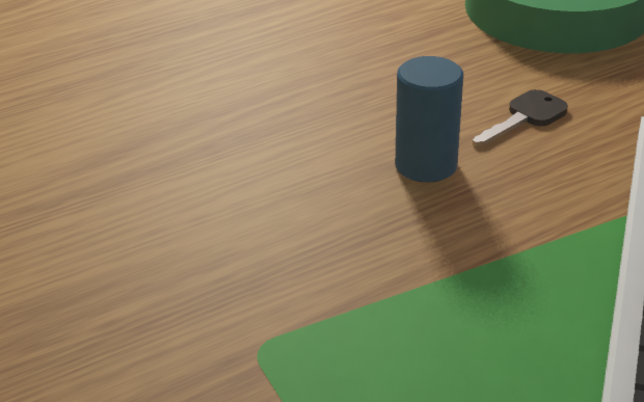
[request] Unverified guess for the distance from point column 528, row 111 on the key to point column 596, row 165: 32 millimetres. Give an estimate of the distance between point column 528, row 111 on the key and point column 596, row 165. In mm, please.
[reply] 48 millimetres
